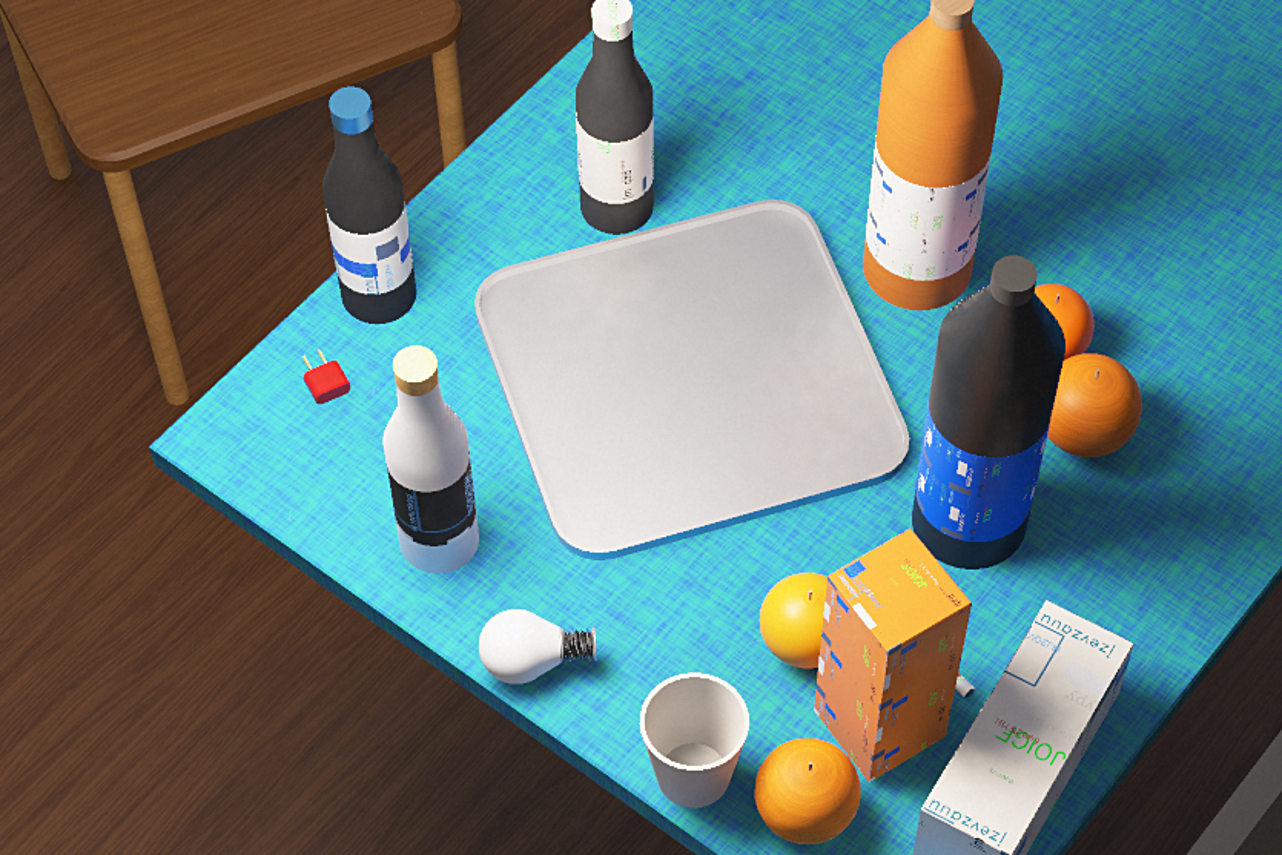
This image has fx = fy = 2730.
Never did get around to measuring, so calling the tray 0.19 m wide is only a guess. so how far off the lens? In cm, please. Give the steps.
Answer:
True size: about 28.6 cm
Edges: (516, 425), (862, 327)
Size in the image = sqrt((862 - 516)^2 + (425 - 327)^2) = 360 px
Distance = focal length * true size / size in the image = 2730 * 28.6 / 360 = 216.9 cm
